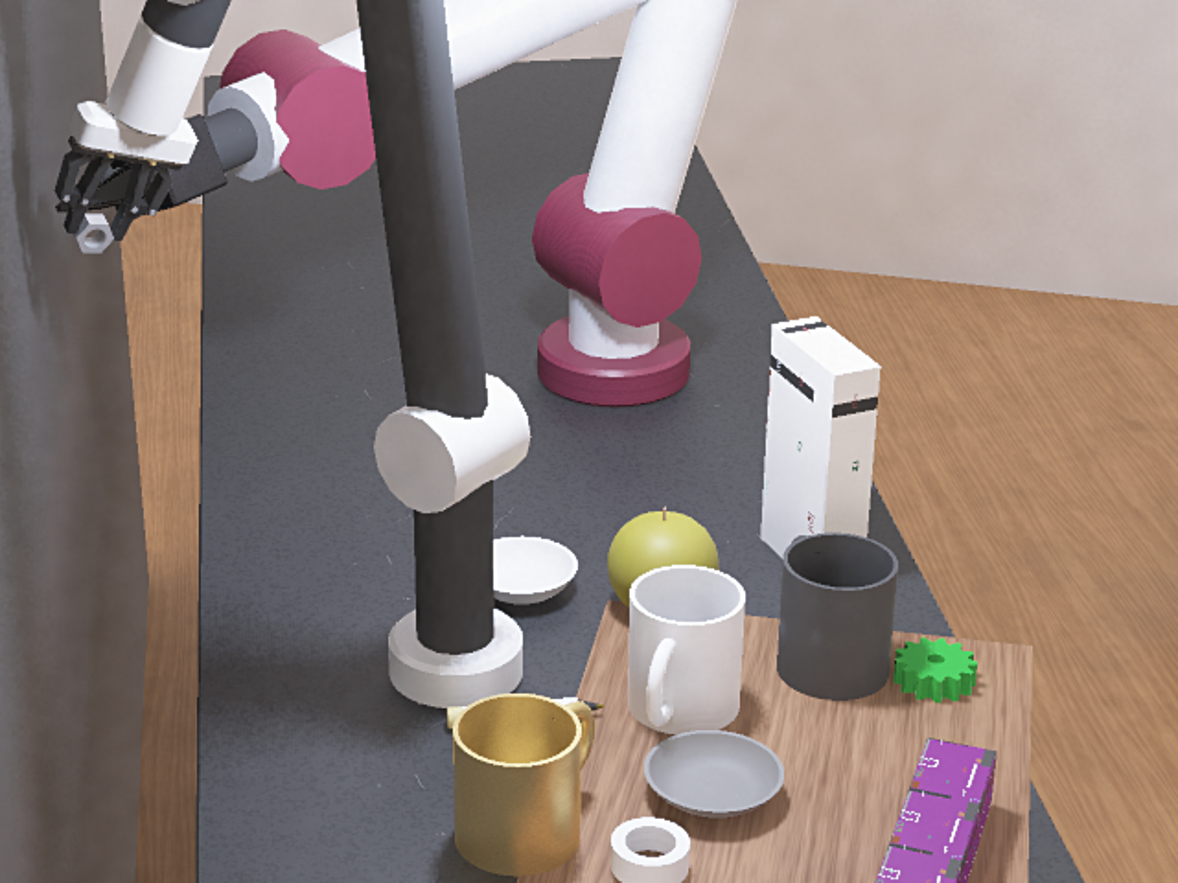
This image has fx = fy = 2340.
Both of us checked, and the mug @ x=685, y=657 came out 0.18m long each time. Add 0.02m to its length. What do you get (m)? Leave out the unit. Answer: 0.2
